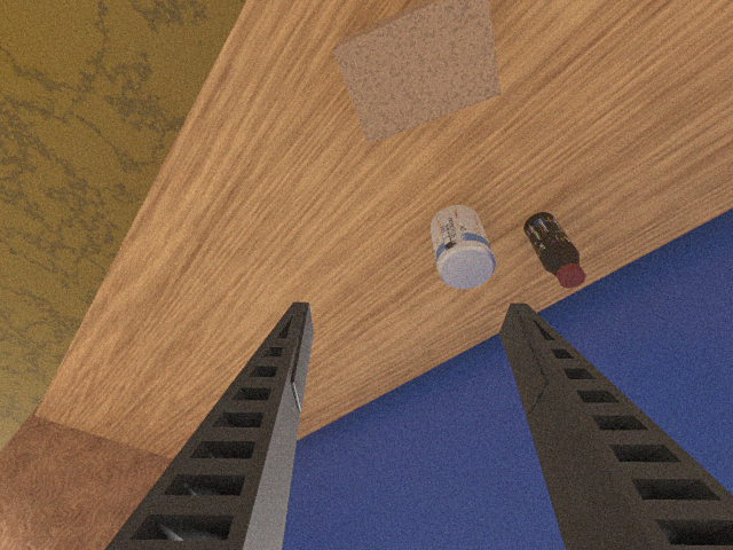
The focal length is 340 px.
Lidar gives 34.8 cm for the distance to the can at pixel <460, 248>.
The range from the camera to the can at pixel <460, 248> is 34.8 cm.
